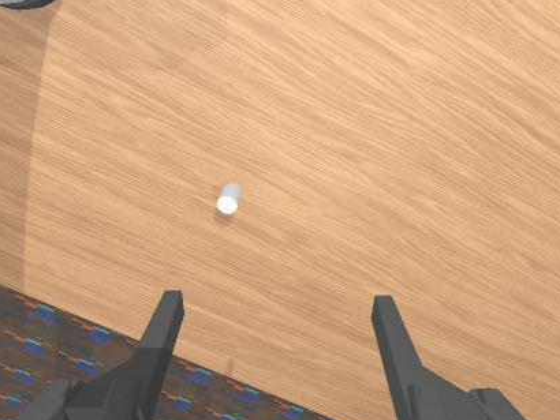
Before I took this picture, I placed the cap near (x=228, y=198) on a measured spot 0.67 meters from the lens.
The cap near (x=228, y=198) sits 0.67 meters from the camera.
